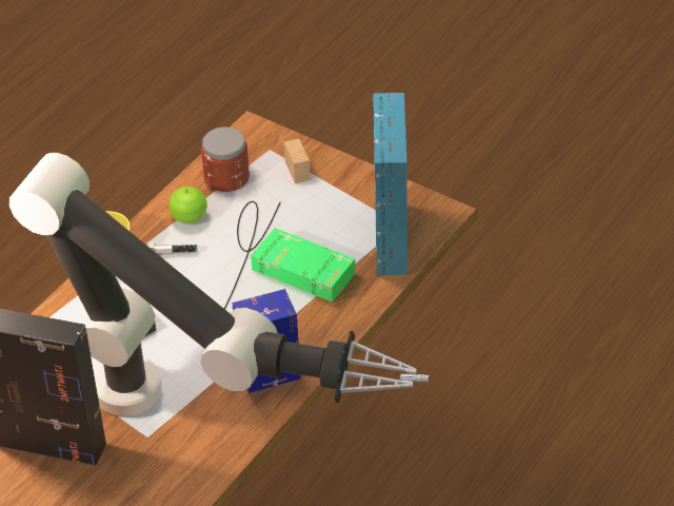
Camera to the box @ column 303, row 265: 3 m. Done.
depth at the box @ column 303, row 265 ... 3 m.
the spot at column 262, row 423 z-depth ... 2.8 m.
